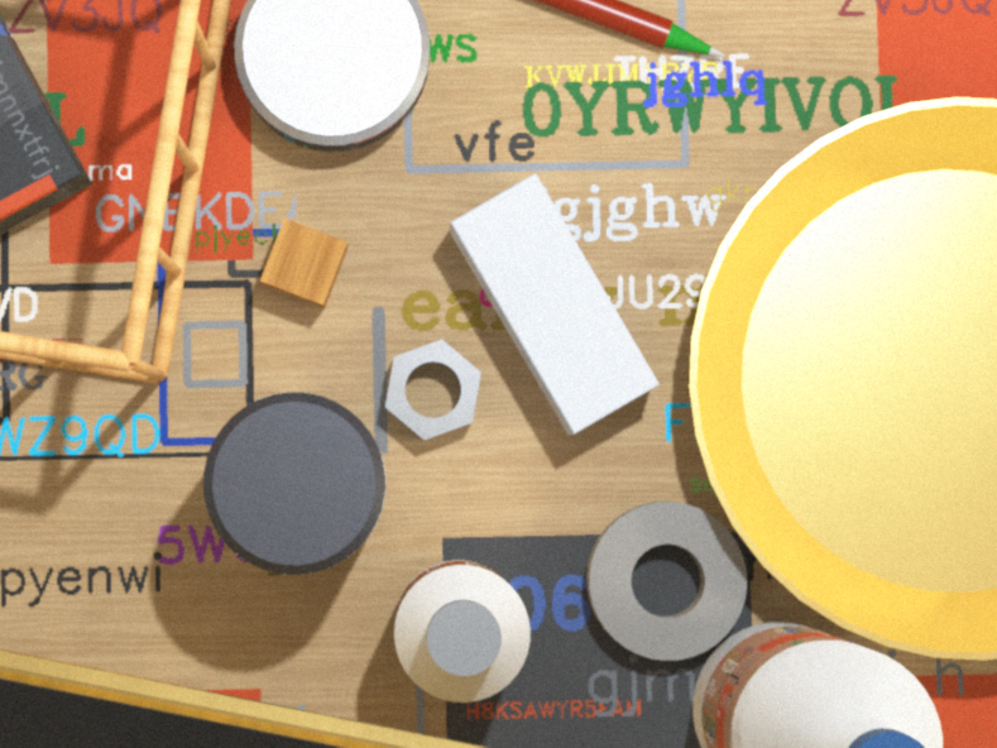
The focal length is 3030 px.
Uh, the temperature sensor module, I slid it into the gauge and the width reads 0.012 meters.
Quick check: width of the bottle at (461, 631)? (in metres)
0.06 meters
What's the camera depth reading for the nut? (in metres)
1.32 meters
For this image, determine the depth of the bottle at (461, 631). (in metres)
1.21 meters
